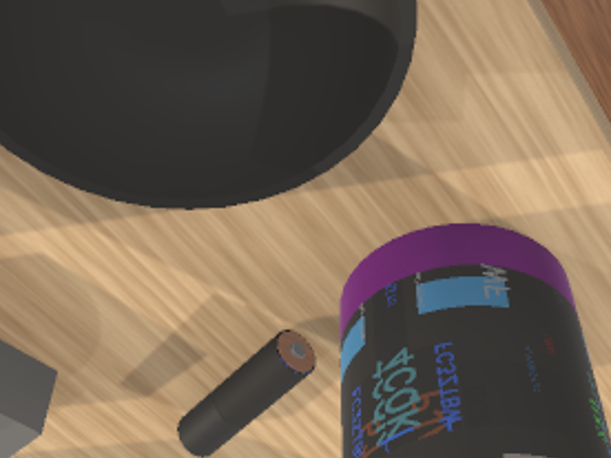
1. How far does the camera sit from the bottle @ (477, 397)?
approximately 8.7 inches
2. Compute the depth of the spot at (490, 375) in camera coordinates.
approximately 8.9 inches
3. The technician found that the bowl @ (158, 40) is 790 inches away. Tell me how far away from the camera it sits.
790 inches can't be right. It looks like about 8.6 inches.
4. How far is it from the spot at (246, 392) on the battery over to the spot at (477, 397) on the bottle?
approximately 3.4 inches
